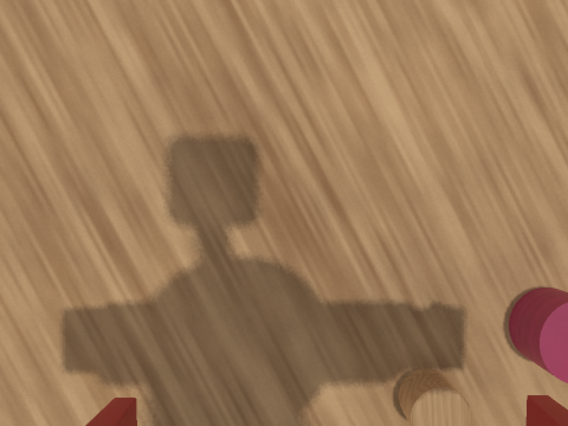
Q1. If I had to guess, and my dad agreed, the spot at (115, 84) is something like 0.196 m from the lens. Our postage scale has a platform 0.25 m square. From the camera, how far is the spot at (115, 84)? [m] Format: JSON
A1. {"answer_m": 0.23}

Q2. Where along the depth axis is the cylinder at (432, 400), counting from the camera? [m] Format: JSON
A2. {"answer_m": 0.205}

